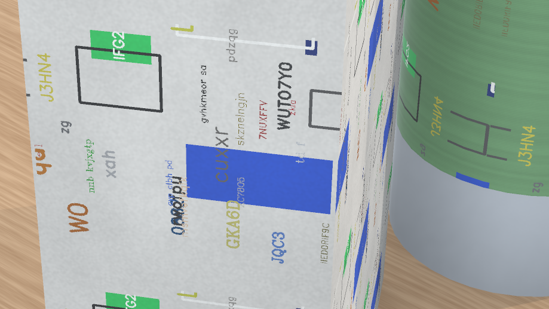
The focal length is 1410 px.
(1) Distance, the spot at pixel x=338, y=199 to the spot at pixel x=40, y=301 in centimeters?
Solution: They're about 20.9cm apart.
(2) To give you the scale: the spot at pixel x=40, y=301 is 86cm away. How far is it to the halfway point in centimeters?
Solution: It works out to 43cm.
